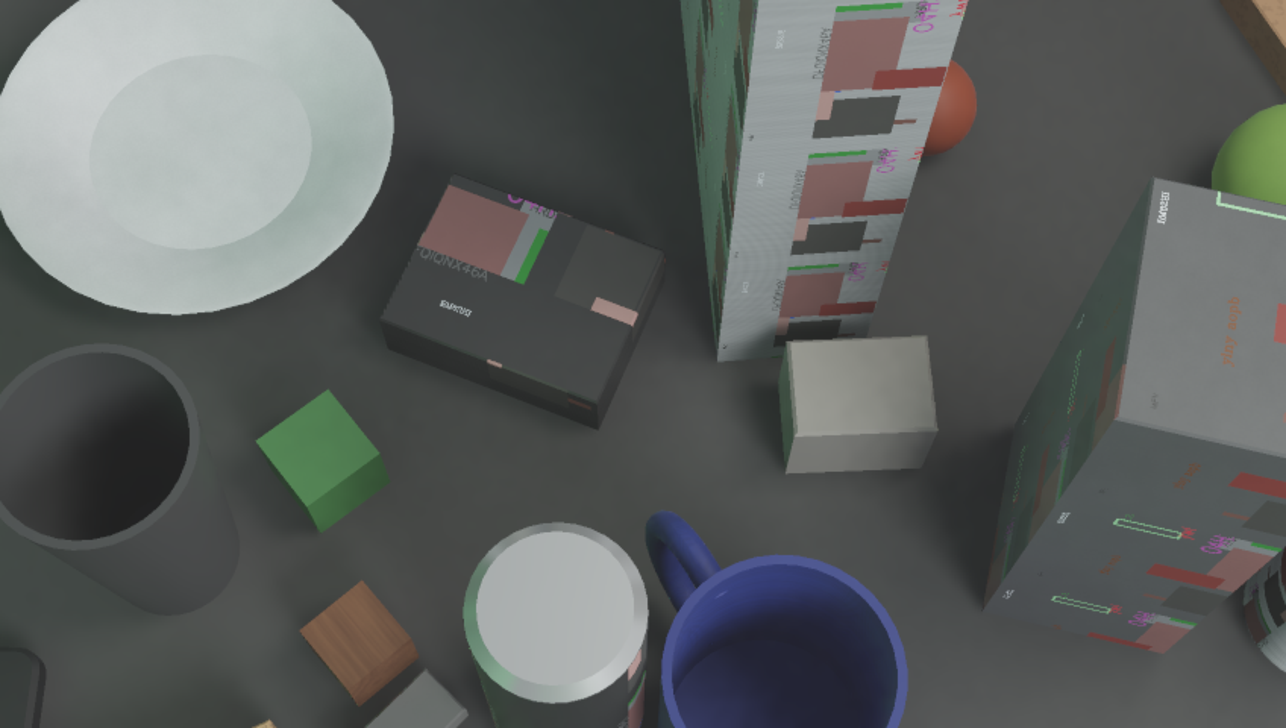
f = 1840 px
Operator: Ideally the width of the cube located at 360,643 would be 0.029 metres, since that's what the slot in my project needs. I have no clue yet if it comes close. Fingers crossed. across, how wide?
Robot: 0.028 metres
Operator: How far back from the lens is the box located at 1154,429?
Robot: 0.48 metres
